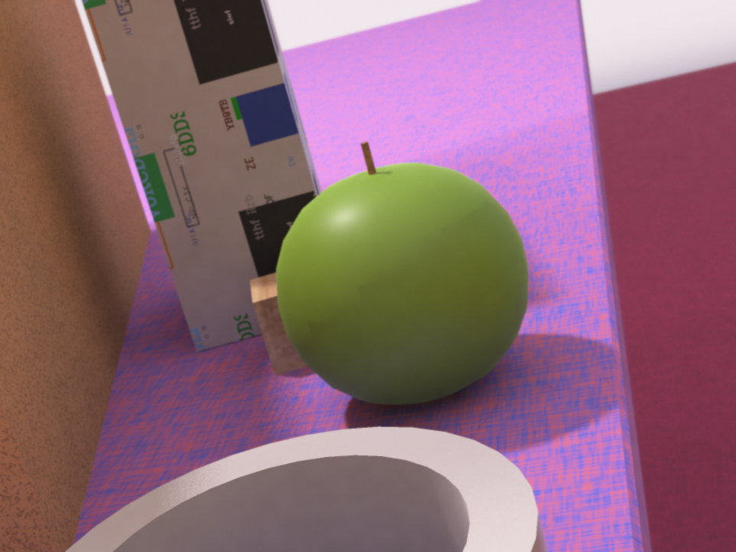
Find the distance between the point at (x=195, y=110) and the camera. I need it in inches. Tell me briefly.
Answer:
About 18.1 inches from the camera.
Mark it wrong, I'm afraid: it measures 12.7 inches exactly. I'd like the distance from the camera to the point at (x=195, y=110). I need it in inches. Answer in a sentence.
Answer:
That's given as 12.7 inches.
